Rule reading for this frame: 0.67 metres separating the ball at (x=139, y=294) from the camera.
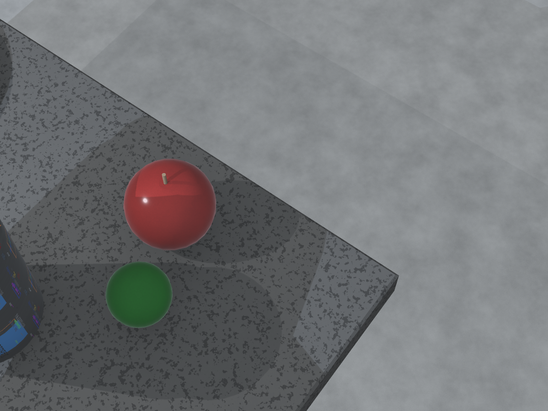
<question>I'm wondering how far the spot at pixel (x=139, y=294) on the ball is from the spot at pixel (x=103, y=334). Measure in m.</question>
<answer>0.063 metres</answer>
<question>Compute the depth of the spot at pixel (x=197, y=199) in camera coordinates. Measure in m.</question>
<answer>0.699 metres</answer>
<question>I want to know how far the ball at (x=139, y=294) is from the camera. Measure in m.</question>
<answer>0.67 metres</answer>
